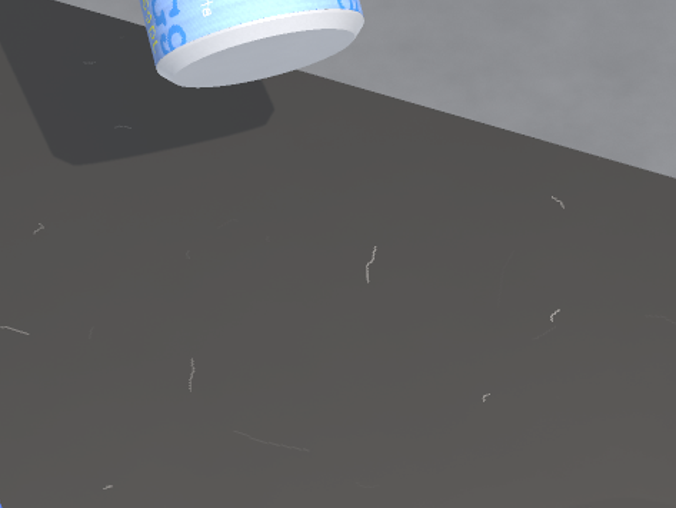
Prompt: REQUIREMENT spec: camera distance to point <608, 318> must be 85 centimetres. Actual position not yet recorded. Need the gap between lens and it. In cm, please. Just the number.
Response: 107.4

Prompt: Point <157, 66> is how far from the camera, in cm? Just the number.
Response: 99.5

